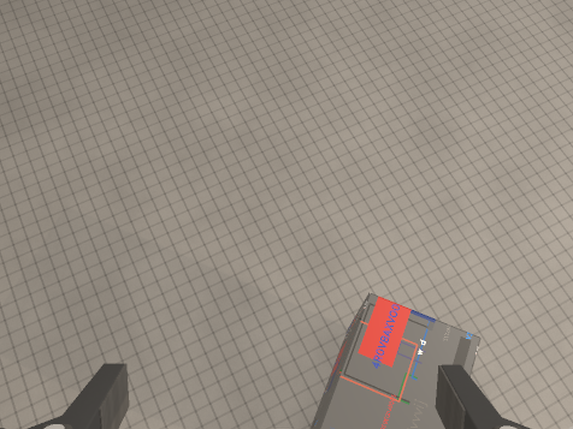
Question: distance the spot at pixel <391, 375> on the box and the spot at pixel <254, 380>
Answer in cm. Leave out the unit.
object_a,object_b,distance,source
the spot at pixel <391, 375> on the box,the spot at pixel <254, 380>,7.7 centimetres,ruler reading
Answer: 7.7

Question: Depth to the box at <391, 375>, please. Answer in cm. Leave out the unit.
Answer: 17.9

